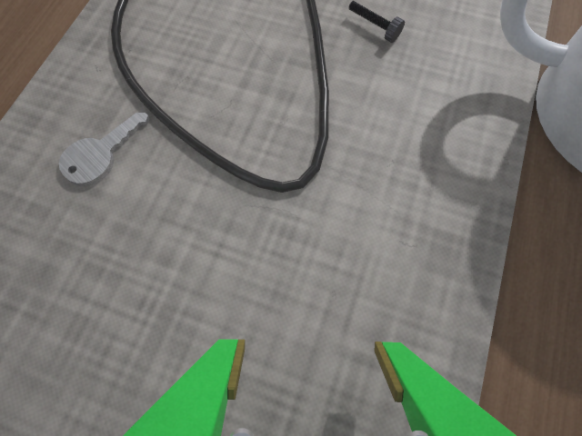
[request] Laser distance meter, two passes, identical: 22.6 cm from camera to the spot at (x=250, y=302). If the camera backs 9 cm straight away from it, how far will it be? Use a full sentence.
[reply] That comes to 31.6 cm.
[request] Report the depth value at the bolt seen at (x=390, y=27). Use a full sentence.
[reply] Relative to the camera, the bolt seen at (x=390, y=27) sits at a depth of 28.1 cm.
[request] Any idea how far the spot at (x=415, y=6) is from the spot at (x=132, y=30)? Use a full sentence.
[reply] Measured point to point, the spot at (x=415, y=6) and the spot at (x=132, y=30) are 21.1 cm apart.
